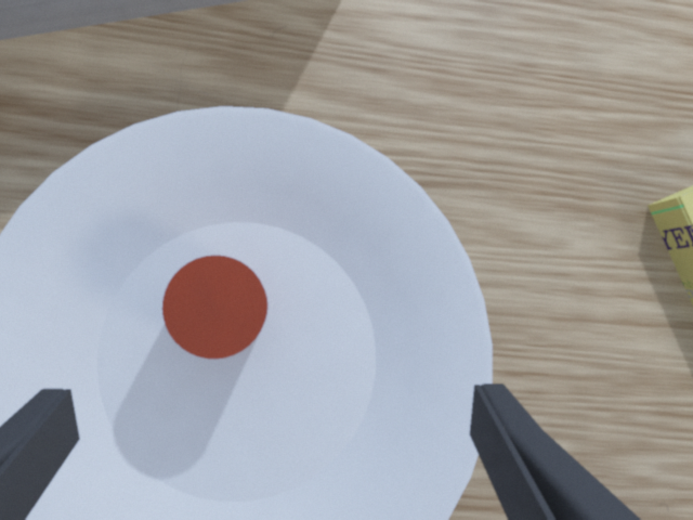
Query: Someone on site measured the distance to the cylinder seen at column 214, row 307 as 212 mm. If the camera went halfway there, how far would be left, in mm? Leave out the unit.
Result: 106
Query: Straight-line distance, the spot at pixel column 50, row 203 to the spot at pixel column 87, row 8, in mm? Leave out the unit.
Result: 99
